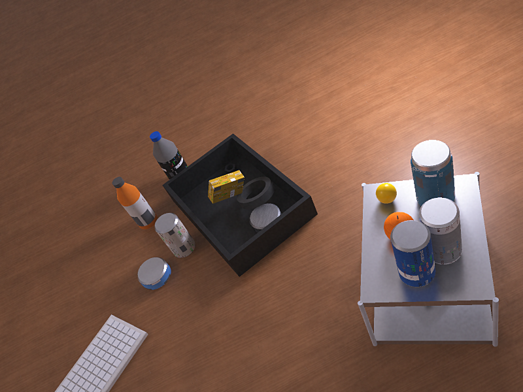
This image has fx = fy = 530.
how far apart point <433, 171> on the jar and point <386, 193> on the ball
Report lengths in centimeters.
about 12.6 centimetres
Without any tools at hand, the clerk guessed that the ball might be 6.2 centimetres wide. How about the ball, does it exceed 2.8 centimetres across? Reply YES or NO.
YES
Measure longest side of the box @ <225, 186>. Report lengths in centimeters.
about 9.8 centimetres
